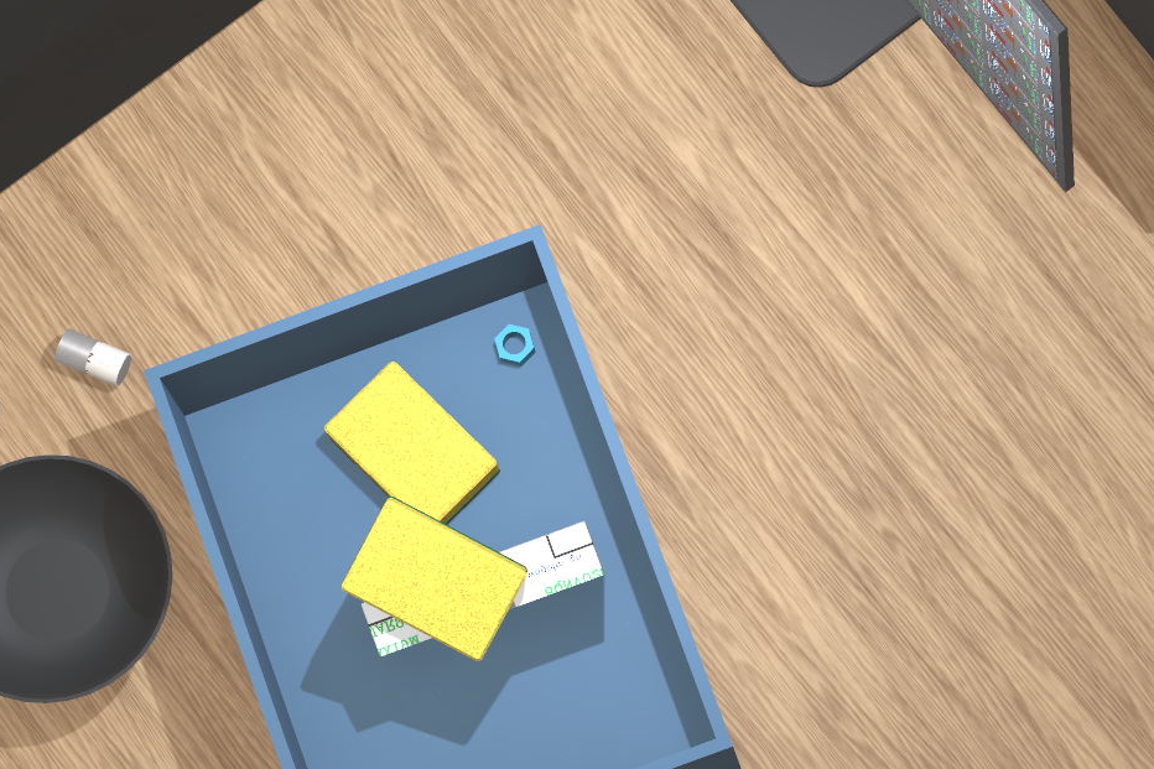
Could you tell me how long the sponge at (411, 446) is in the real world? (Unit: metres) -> 0.11 metres
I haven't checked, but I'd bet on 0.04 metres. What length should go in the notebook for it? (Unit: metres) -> 0.11 metres
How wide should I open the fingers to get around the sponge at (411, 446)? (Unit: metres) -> 0.07 metres
